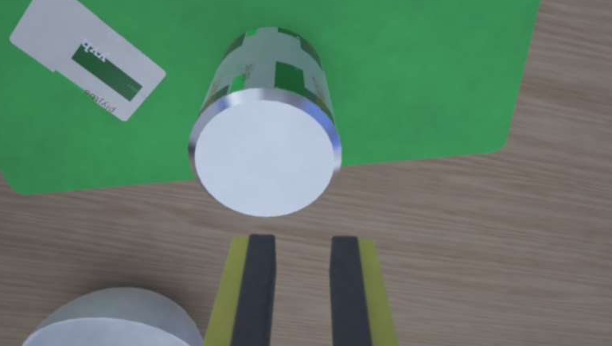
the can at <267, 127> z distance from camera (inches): 6.8
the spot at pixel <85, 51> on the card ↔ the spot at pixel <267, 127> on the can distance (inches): 6.5
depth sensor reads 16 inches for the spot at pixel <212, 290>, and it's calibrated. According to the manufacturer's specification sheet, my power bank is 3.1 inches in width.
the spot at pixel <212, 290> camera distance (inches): 16
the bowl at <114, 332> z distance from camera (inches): 16.9
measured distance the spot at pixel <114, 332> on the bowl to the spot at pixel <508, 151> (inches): 17.3
